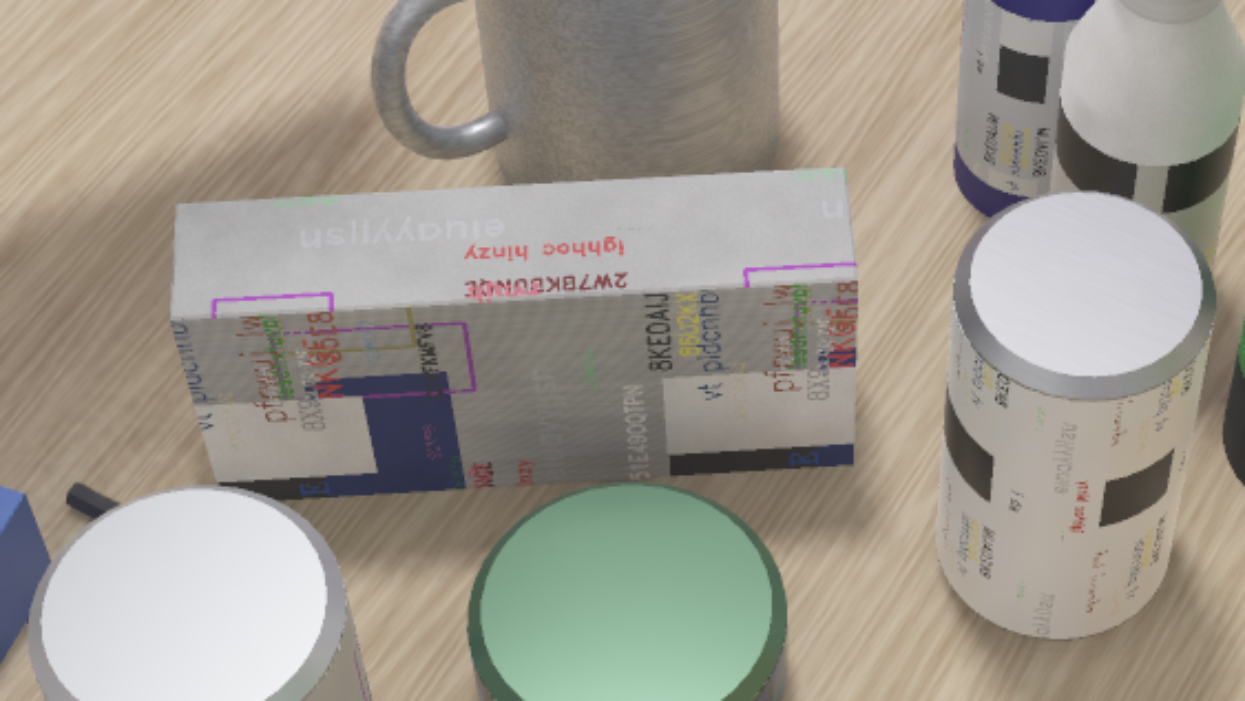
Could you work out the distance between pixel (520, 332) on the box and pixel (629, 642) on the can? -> about 3.4 inches
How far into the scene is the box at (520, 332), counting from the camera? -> about 31.2 inches
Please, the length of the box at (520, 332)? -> about 7.1 inches
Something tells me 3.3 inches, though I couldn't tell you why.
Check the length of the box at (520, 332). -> about 7.1 inches
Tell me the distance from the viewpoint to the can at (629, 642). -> about 30.8 inches
